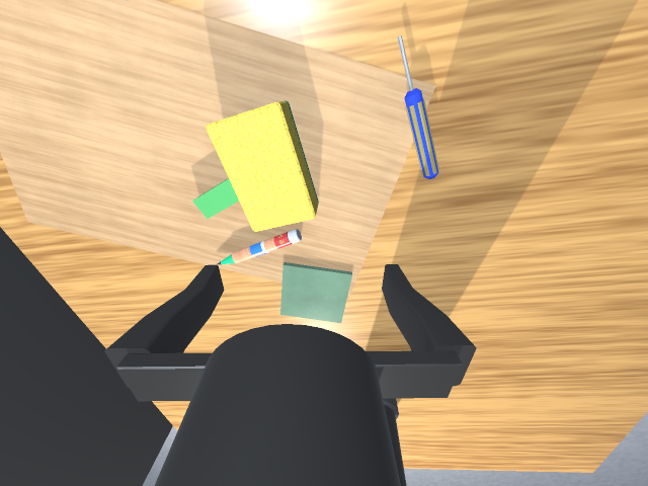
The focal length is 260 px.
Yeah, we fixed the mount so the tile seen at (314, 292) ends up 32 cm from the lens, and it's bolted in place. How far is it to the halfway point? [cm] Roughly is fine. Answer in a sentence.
Going by the figure you gave, it's 16 cm.
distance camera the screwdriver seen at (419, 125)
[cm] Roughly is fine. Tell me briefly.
21 cm from the camera.
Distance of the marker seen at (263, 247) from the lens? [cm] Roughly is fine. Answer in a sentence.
The depth is 28 cm.
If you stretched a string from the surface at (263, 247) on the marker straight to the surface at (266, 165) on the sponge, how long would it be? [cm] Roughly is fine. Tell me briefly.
10 cm
